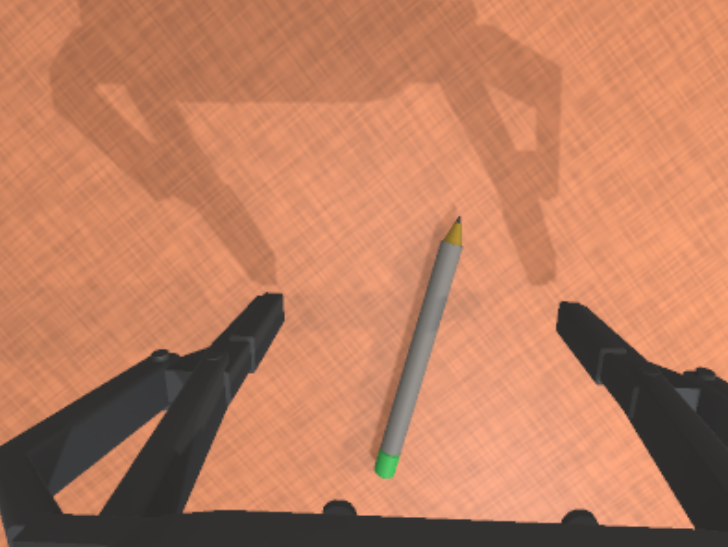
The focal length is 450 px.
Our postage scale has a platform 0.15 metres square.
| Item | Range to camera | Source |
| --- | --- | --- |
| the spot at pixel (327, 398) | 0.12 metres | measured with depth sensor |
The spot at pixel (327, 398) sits 0.12 metres from the camera.
